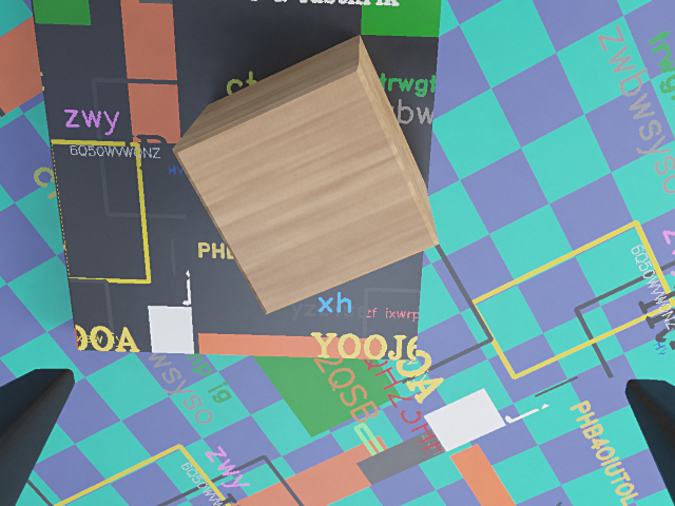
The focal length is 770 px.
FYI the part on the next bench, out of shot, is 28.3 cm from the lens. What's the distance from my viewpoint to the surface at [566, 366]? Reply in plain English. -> Roughly 29.1 cm from the viewpoint.
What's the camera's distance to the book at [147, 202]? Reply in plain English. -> Roughly 25.5 cm from the viewpoint.
